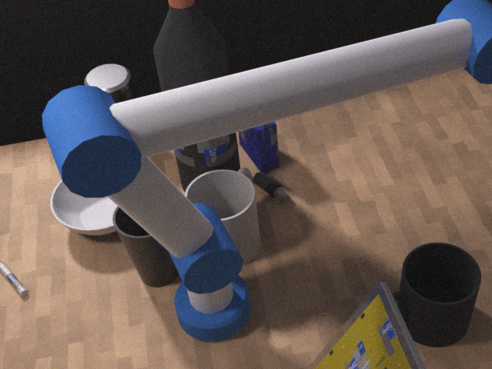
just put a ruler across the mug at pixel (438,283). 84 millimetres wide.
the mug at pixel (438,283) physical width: 84 millimetres.
